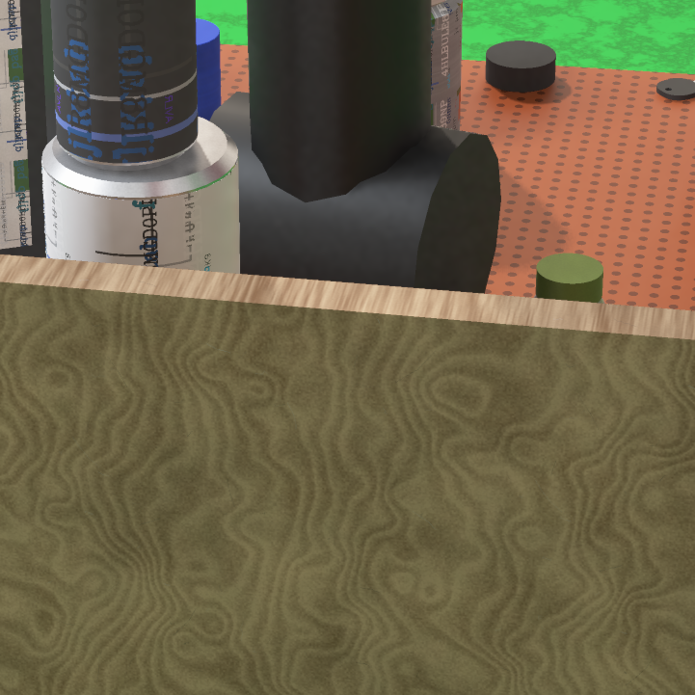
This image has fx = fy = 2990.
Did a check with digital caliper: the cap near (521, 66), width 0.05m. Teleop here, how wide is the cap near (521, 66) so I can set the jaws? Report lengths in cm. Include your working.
Actual size = 5.0 cm (given)
So the width is 5.0 cm.
